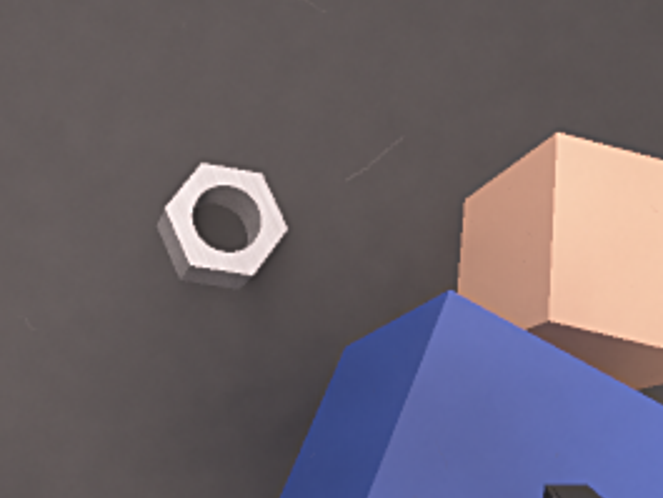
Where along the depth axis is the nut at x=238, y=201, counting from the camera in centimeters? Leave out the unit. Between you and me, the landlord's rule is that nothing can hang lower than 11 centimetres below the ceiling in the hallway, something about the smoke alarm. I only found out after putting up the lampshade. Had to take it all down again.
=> 21.9
